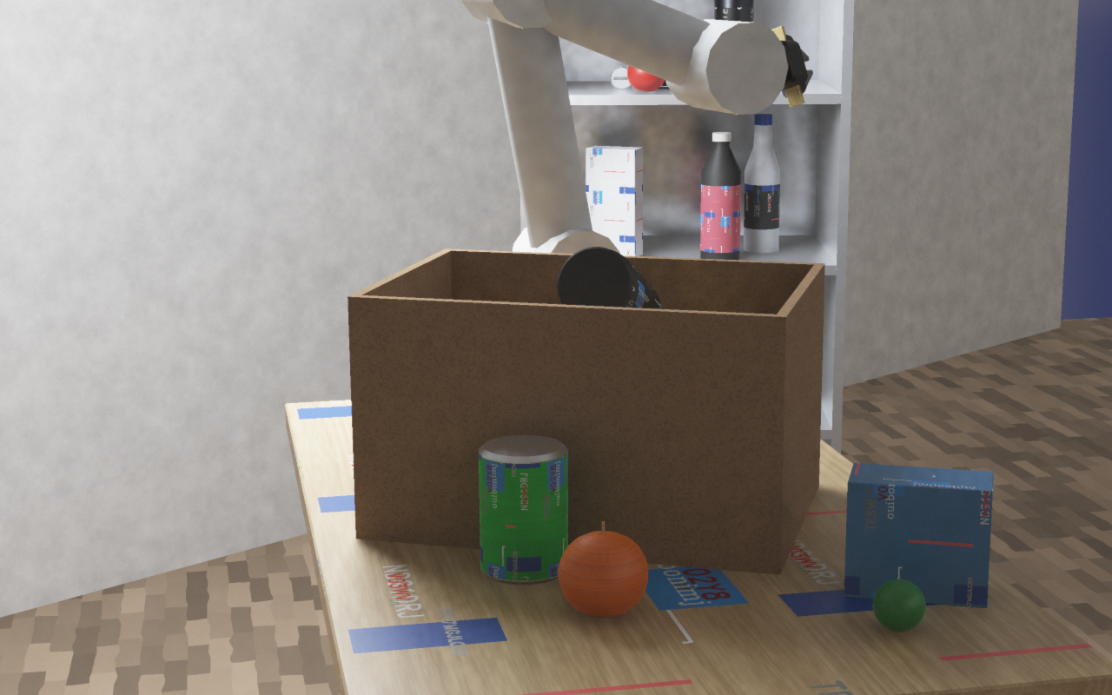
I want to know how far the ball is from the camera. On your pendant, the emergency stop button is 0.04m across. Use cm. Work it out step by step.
Actual size ≈ 3.9 cm
Edge pixels: (873, 605), (925, 605)
Apparent size = 925 - 873 = 52 px
Focal length ≈ 1760 px
Distance from the camera = focal length × actual size / apparent size = 1760 × 3.9 / 52 = 132.0 cm
